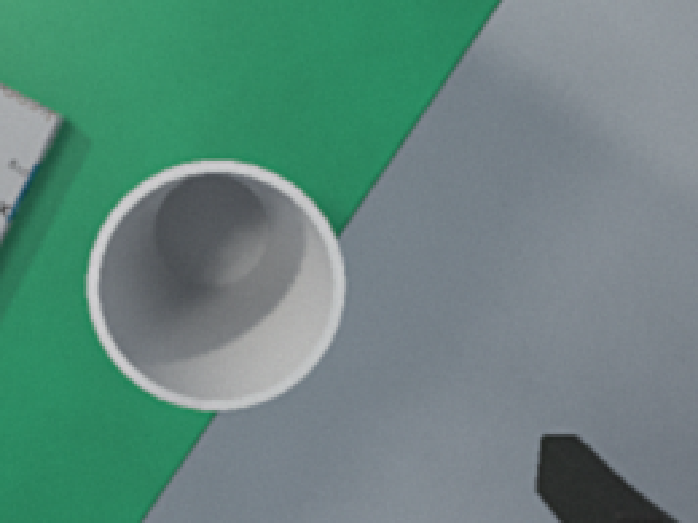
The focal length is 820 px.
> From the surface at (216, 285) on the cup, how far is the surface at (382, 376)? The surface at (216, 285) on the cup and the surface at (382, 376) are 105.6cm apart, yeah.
105.6cm
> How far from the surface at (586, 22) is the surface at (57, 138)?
112.9cm
